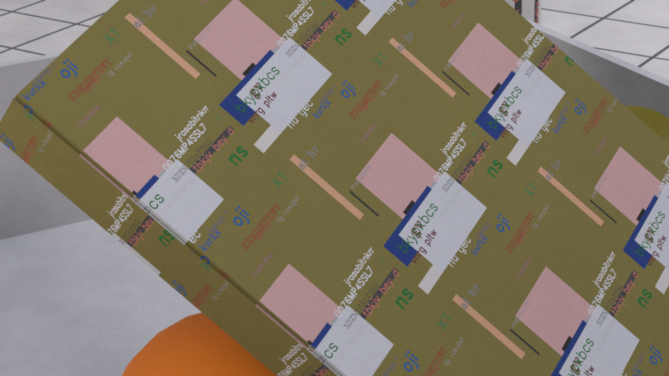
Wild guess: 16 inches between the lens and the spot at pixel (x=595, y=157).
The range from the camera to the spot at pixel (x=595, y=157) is 17 inches.
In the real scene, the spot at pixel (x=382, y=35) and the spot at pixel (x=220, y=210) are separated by 3.1 inches, point to point.
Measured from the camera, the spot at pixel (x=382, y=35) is 16.4 inches away.
